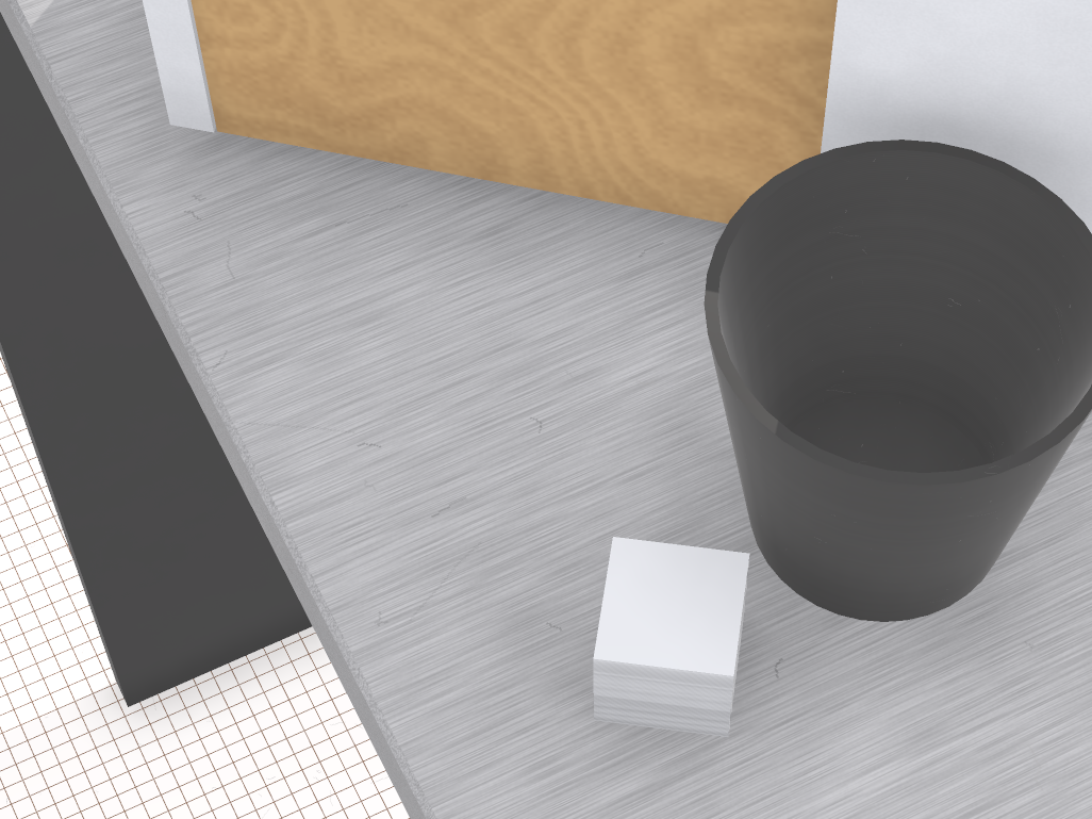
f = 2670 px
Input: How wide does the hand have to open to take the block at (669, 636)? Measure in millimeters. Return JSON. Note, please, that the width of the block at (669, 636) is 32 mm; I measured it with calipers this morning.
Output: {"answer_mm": 32}
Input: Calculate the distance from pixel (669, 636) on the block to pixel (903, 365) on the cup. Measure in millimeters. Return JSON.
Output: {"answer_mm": 103}
